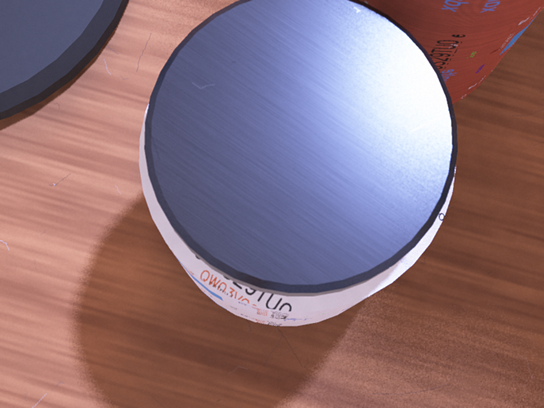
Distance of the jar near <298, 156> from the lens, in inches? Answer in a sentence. The jar near <298, 156> sits about 9.1 in away.
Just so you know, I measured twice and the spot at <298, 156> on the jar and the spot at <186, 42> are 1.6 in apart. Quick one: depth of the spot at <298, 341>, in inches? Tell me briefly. 12.8 in.
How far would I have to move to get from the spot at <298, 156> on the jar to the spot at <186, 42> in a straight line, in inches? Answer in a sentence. I get 1.6 in.
